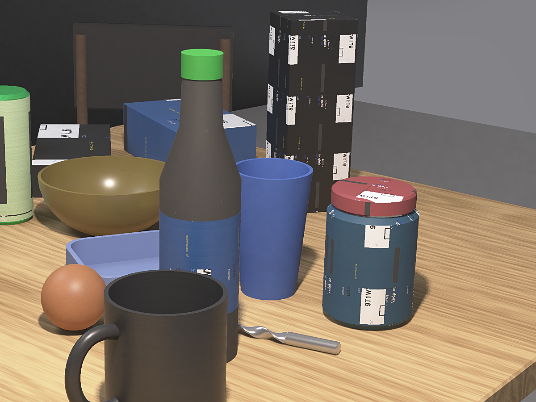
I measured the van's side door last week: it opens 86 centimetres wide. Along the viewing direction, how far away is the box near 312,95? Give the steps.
Physical span ≈ 21.3 cm
Endpoints: (308, 212), (314, 11)
Span in the image = √((314 − 308)² + (212 − 11)²) = 201 px
Focal length ≈ 1120 px
Distance from the camera = focal length × physical span / span in the image = 1120 × 21.3 / 201 = 118.7 cm
